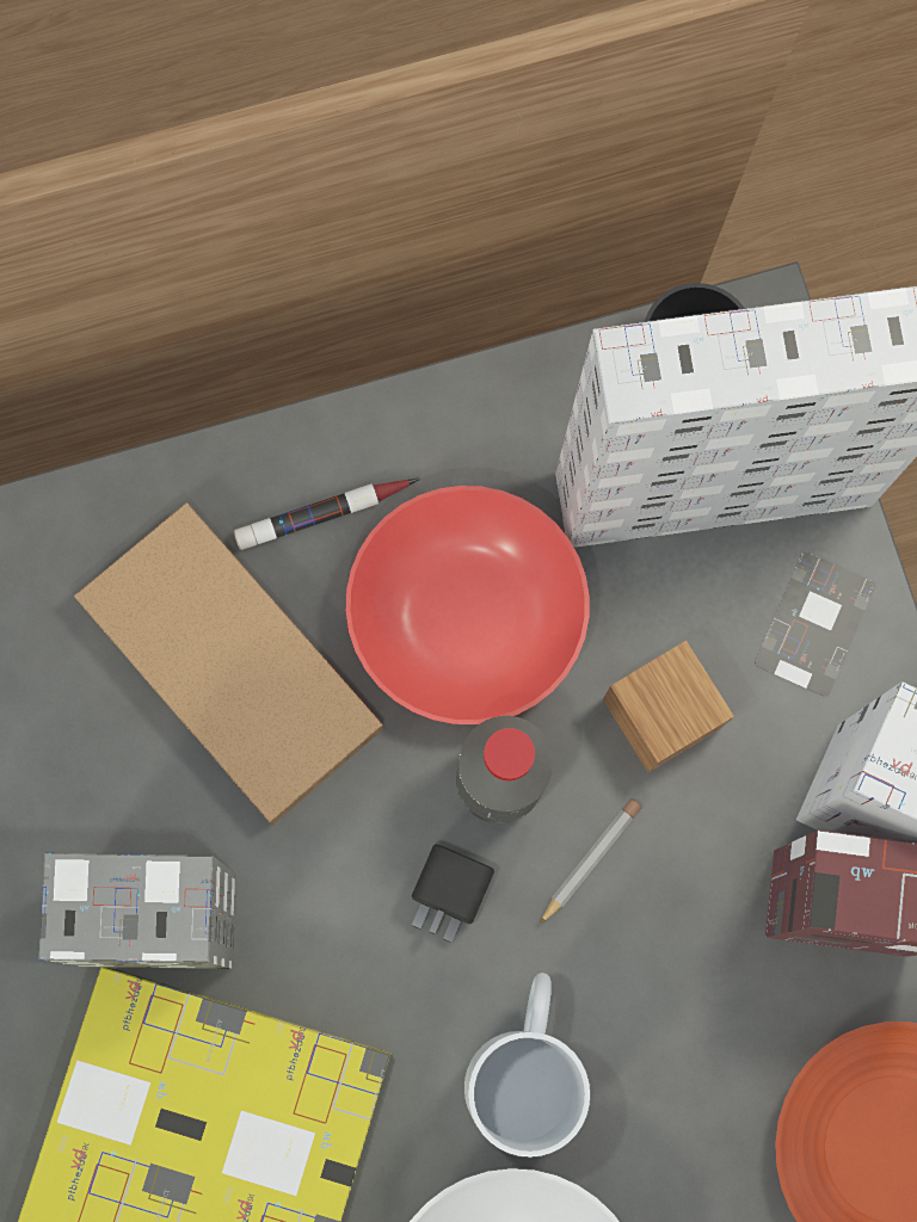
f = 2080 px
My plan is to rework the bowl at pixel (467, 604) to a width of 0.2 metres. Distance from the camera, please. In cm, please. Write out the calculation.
Physical span ≈ 15.7 cm
Edge pixels: (346, 605), (588, 605)
Apparent span = 588 - 346 = 242 px
Depth = focal length × physical span / apparent span = 2080 × 15.7 / 242 = 134.9 cm
